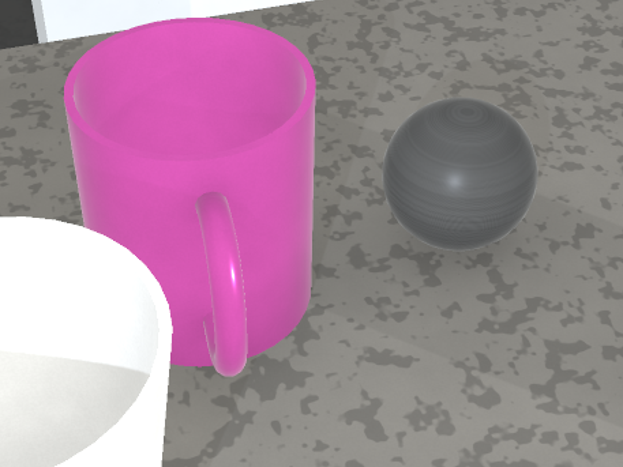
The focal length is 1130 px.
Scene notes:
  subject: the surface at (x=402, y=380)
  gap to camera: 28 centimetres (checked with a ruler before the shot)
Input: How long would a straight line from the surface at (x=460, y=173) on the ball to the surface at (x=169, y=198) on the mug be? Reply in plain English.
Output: A string stretched from the surface at (x=460, y=173) on the ball to the surface at (x=169, y=198) on the mug would measure 8 centimetres.
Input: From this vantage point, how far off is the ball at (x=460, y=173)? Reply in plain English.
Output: The range from the camera to the ball at (x=460, y=173) is 28.7 centimetres.
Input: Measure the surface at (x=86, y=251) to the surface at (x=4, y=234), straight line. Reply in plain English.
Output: Going straight from the surface at (x=86, y=251) to the surface at (x=4, y=234) covers 1.6 centimetres.
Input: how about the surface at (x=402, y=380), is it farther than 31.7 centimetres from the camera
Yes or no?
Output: no
